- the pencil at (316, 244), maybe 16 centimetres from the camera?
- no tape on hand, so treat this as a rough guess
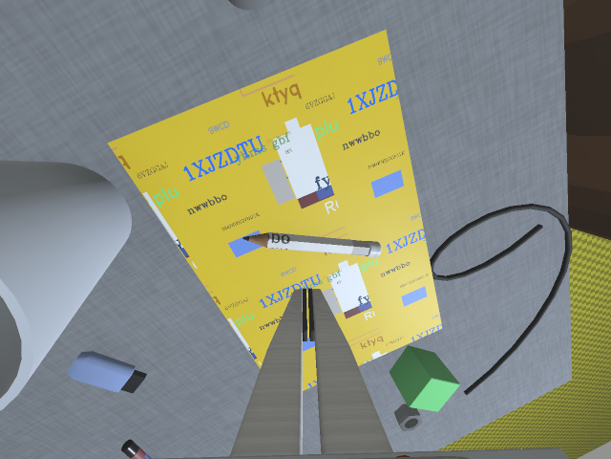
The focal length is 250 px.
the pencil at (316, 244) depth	16.1 centimetres
